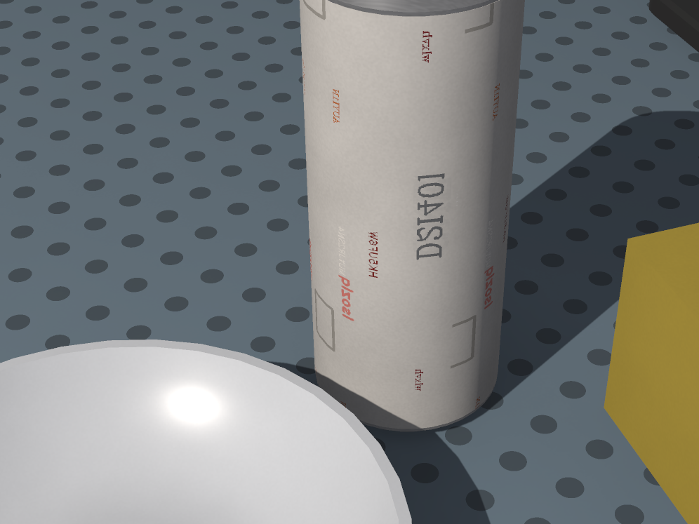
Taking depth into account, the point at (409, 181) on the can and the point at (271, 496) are 9 centimeters apart.
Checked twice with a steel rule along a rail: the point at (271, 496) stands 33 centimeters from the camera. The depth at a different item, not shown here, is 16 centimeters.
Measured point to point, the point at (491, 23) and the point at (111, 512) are 15 centimeters apart.
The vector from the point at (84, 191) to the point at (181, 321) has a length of 8 centimeters.
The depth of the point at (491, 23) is 29 centimeters.
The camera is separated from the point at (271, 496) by 33 centimeters.
